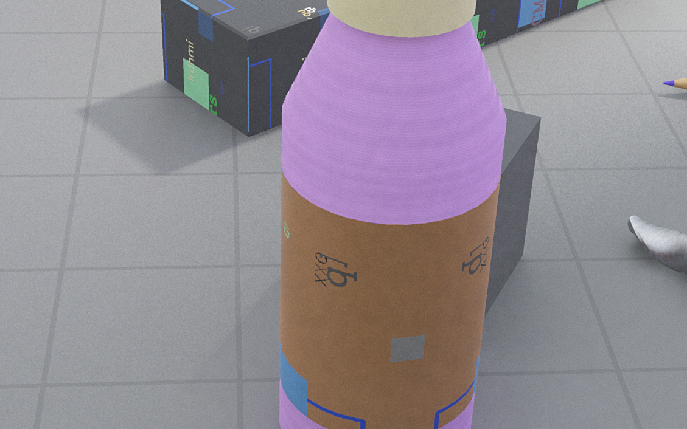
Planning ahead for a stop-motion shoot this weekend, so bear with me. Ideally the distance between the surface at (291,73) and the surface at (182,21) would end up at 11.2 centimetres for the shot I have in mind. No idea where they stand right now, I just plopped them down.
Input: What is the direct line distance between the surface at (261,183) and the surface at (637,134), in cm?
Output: ~13 centimetres.
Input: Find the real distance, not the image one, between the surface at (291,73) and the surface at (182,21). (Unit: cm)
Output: ~4.1 centimetres.
